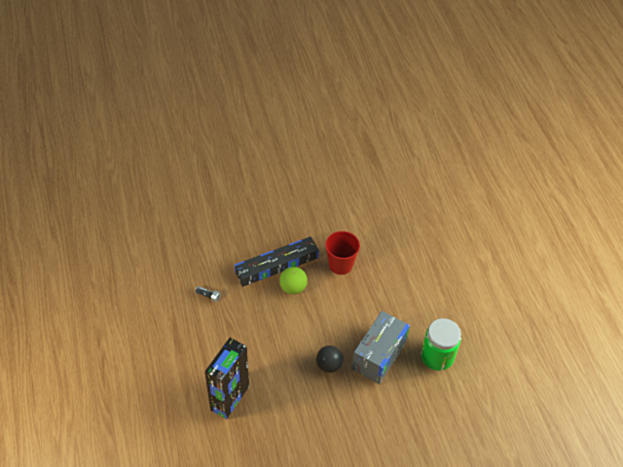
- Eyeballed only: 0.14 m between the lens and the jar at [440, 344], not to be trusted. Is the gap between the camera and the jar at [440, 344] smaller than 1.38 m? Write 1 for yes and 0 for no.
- 0
